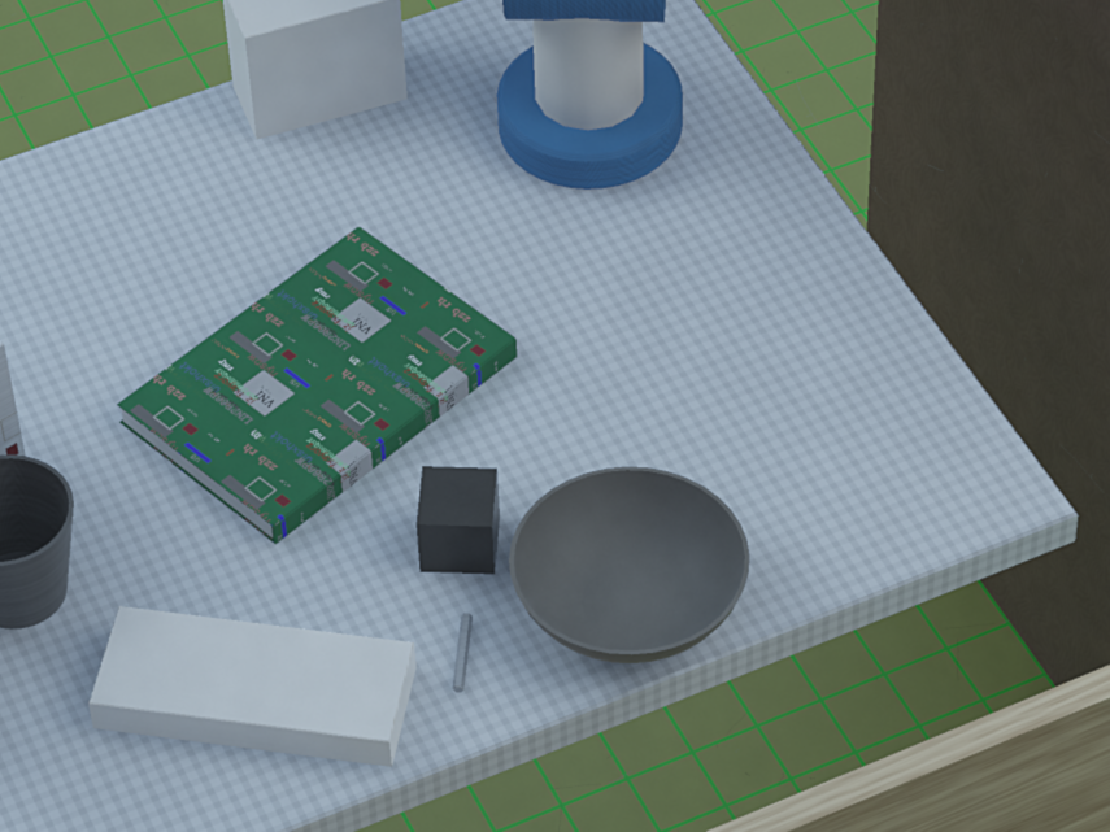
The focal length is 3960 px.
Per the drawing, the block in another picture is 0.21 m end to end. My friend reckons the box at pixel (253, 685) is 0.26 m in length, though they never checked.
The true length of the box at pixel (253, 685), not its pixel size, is 0.19 m.
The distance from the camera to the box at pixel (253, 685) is 2.43 m.
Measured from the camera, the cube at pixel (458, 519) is 2.48 m away.
